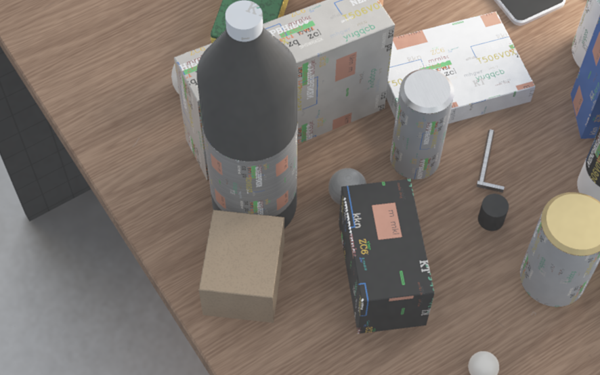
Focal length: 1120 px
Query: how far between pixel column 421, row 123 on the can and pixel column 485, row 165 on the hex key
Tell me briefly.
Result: About 133 millimeters apart.
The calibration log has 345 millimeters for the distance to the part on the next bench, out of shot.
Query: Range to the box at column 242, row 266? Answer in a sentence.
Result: I'd estimate 1071 millimeters.
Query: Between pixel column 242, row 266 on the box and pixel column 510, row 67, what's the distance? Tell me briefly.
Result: Estimated: 386 millimeters.
